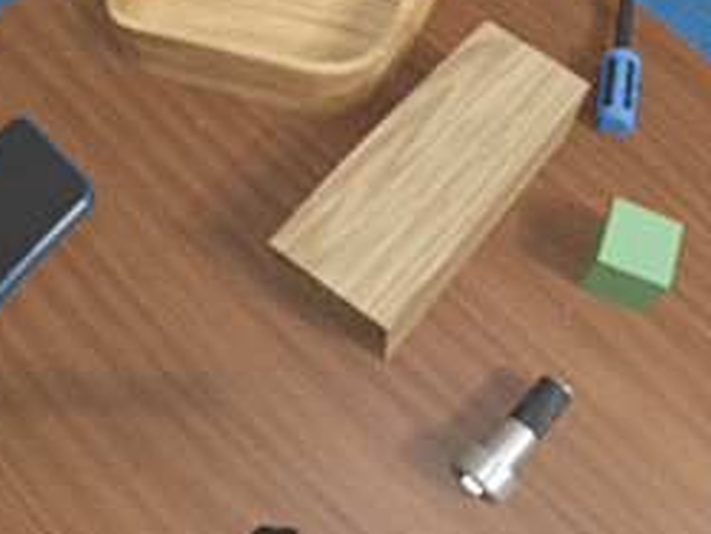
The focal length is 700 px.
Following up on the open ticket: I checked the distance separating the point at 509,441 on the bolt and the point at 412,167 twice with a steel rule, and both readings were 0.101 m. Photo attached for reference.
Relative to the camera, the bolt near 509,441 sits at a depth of 0.227 m.
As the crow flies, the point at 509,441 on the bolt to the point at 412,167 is 0.101 m.
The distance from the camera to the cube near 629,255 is 0.244 m.
